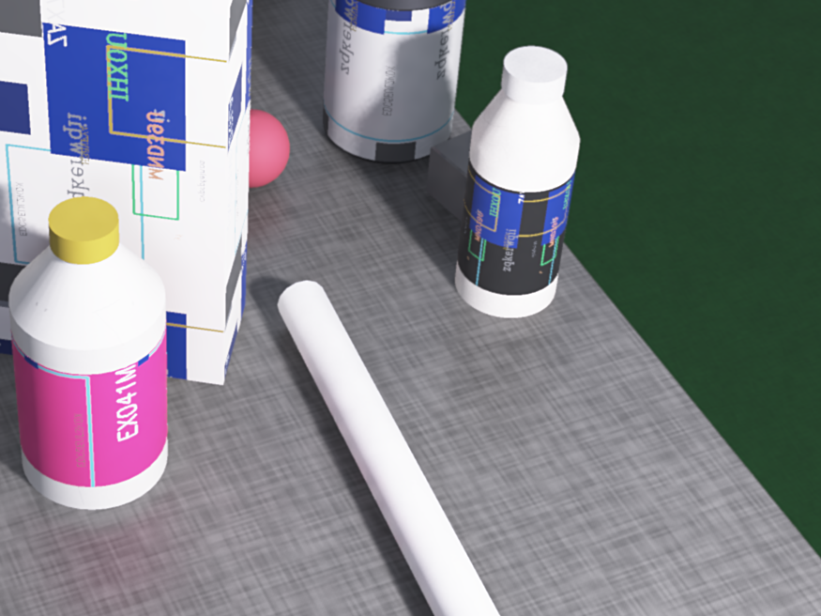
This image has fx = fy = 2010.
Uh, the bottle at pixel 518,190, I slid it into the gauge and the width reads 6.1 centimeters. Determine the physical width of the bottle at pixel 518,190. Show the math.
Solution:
Real size ≈ 6.1 cm (from the question)
No estimate is needed, so the answer is 6.1 cm.
